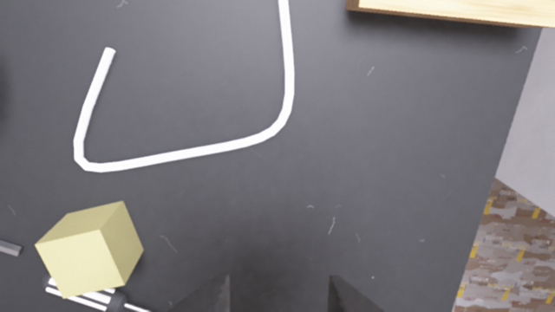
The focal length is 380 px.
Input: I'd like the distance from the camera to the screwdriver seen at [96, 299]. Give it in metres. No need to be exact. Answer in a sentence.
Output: That's 0.24 m.
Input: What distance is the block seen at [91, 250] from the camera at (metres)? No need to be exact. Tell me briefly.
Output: 0.2 m, roughly.
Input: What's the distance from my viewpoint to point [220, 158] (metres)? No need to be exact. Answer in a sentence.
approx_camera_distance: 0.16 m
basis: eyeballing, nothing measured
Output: I'd say 0.22 m.
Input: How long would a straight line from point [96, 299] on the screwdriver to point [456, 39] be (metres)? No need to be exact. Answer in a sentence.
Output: That's roughly 0.27 m.
